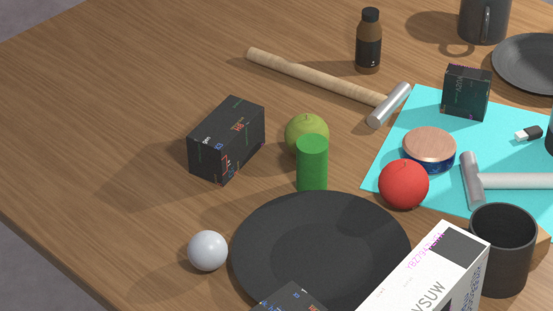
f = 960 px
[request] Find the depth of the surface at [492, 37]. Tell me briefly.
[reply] About 1.748 m.
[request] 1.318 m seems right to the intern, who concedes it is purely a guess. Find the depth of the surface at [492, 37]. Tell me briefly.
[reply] Estimated at 1.748 m.
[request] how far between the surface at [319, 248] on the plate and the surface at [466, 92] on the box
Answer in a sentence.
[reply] I'd say 0.389 m.
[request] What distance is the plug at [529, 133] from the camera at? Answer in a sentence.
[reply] It's 1.542 m away.
